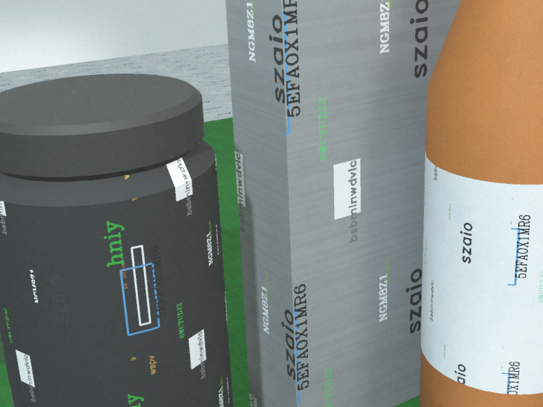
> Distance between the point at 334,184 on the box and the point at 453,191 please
Looks like 4.4 cm.
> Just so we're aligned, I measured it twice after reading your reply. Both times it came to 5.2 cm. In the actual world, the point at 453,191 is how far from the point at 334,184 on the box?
That's given as 5.2 cm.
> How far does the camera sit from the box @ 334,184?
33.7 cm from the camera.
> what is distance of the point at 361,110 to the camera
Depth: 33.4 cm.
